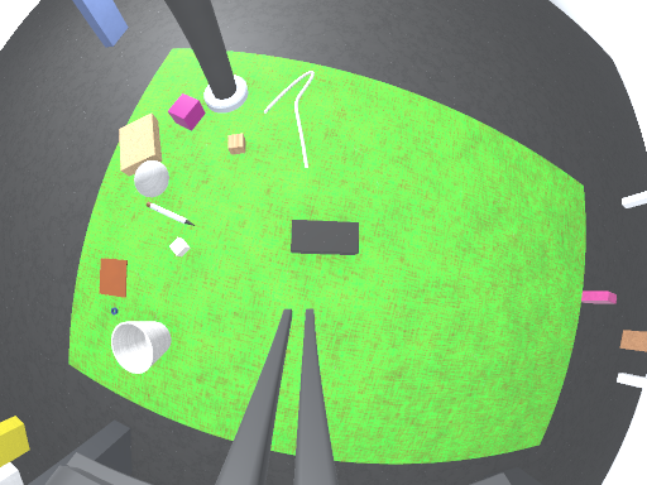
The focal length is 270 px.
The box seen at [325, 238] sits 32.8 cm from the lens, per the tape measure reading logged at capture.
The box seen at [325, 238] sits 32.8 cm from the camera.
